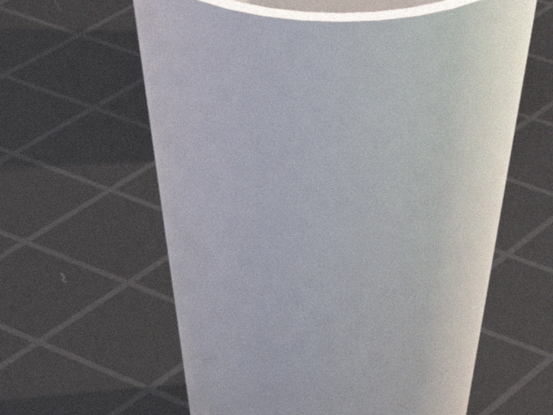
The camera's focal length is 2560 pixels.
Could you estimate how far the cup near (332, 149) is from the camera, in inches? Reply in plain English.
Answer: Estimated at 16.3 inches.
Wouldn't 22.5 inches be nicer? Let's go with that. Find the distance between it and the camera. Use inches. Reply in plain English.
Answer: Around 16.3 inches.
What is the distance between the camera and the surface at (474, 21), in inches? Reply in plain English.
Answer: I'd say 16.1 inches.
